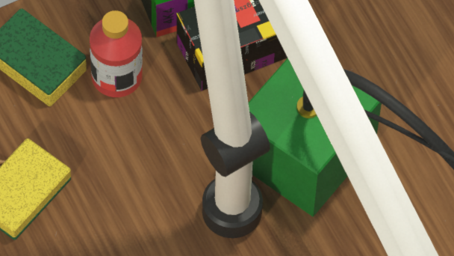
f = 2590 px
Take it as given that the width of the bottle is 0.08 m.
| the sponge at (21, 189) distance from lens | 4.05 m |
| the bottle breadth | 0.08 m |
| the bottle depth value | 4.07 m |
